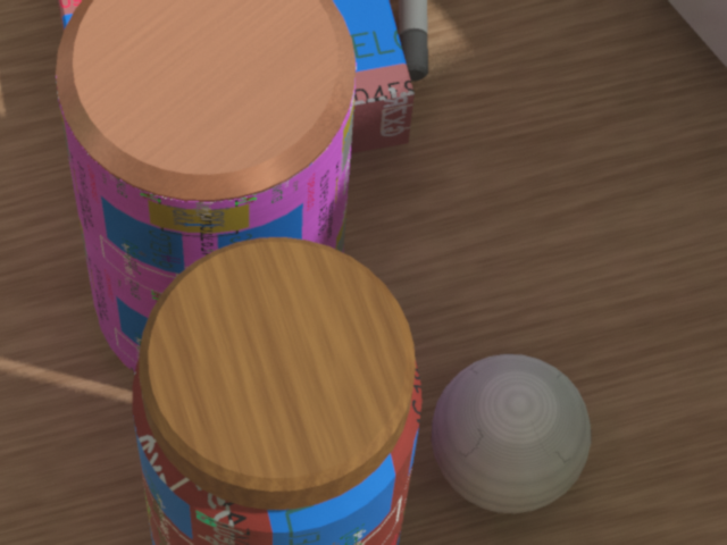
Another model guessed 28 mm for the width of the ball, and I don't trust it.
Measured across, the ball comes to 39 mm.
